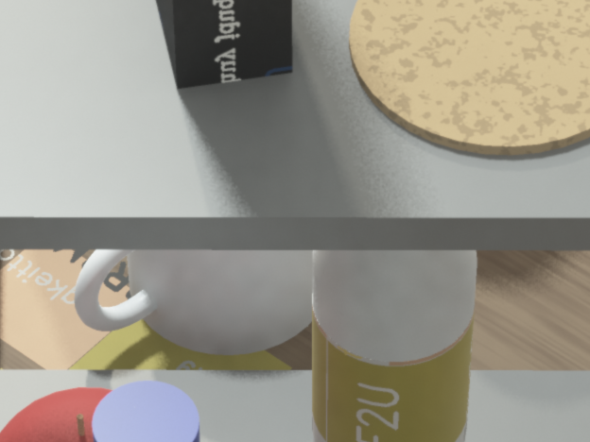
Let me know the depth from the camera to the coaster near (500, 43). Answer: 0.96 m
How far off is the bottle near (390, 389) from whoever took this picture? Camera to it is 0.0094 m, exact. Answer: About 1.1 m, going by the photo. Is 0.0094 m a typo?
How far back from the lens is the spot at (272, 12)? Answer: 0.94 m
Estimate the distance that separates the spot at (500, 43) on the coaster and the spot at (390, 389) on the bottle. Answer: 0.18 m
